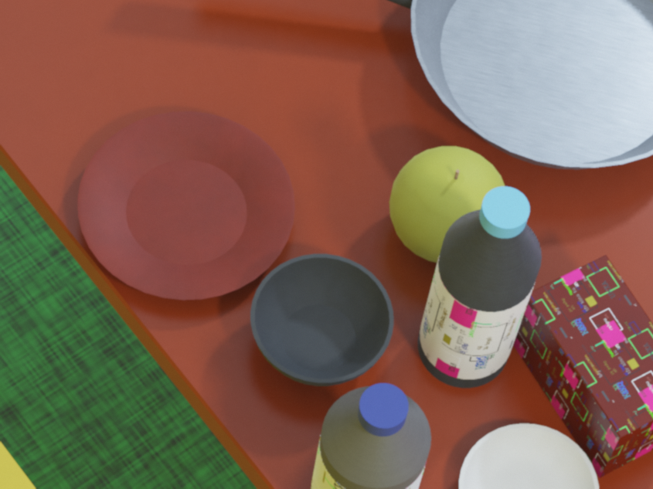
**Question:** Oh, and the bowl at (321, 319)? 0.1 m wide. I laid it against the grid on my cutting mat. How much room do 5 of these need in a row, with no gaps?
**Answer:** 0.5 m

